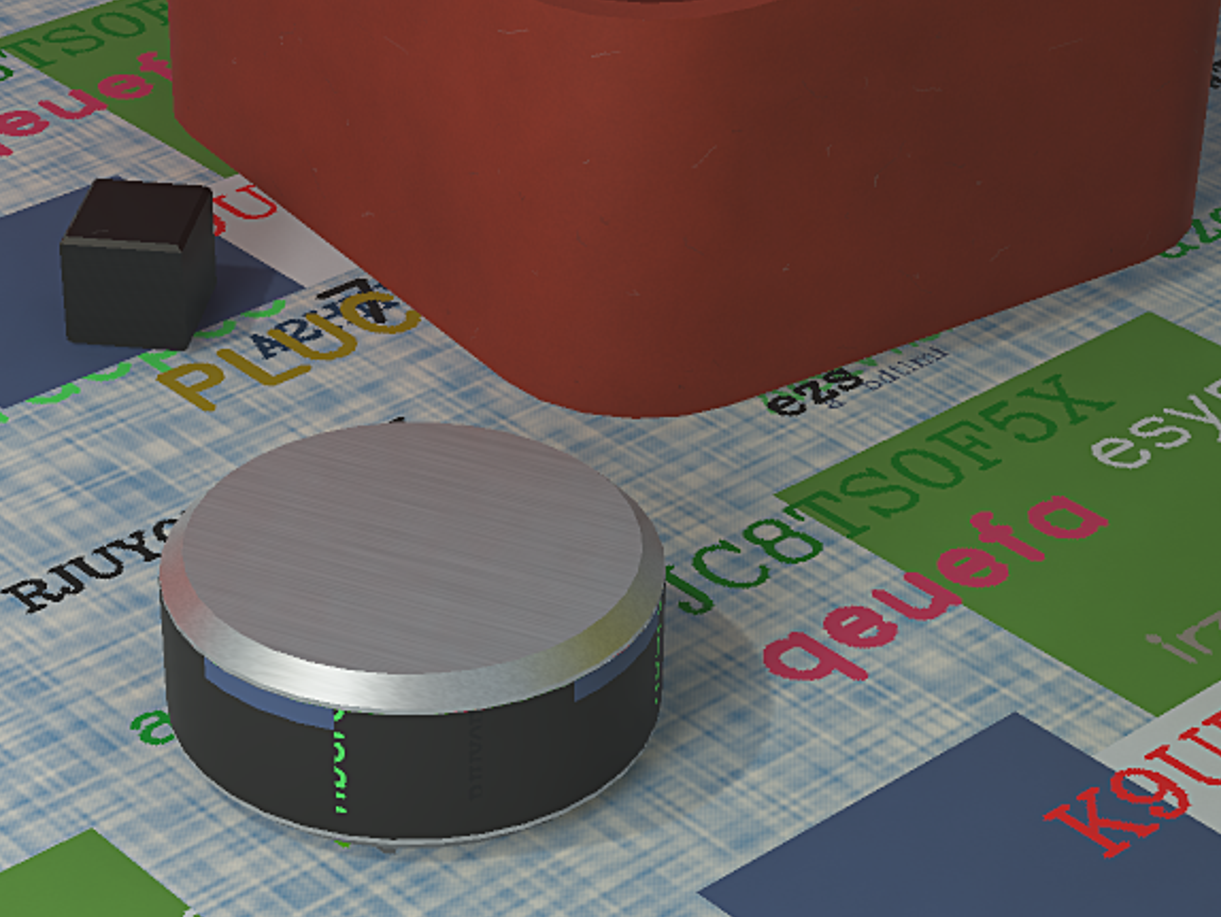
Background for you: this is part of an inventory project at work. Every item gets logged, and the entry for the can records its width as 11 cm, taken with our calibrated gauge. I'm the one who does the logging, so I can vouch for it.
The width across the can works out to 11 cm.
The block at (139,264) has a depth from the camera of 90.3 cm.
